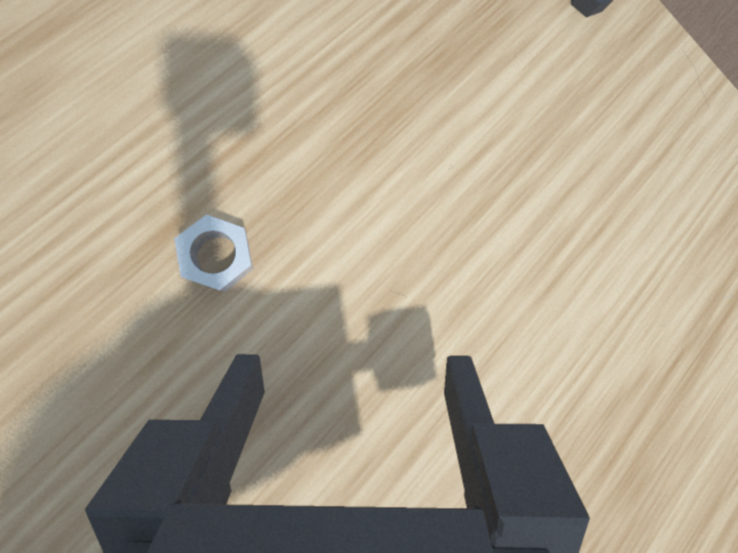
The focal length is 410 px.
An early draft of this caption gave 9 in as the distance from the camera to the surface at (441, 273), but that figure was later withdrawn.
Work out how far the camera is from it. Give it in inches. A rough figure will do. ~7 in
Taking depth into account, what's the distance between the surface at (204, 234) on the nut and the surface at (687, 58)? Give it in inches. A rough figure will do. ~11 in
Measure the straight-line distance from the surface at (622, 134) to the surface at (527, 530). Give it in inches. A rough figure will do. ~8 in
